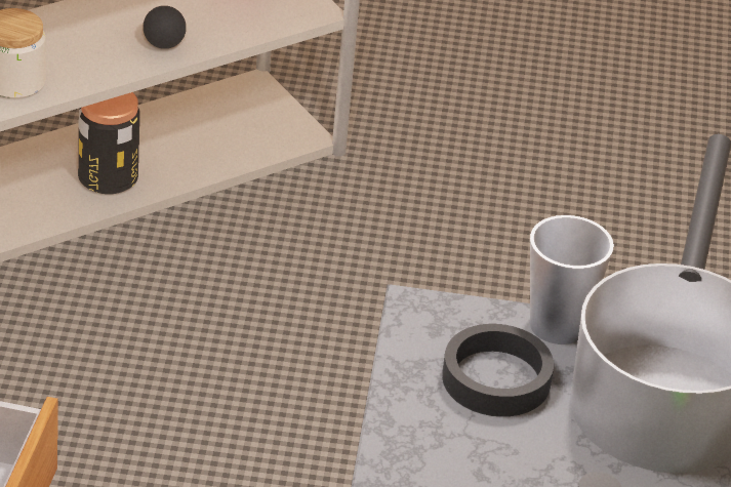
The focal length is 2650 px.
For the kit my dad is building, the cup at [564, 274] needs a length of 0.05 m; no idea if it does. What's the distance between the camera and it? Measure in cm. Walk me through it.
Real size: about 11.4 cm
Edge pixels: (571, 215), (571, 342)
Size in pixels = 342 - 215 = 127 px
Distance from the camera = focal length * real size / size in pixels = 2650 * 11.4 / 127 = 237.9 cm
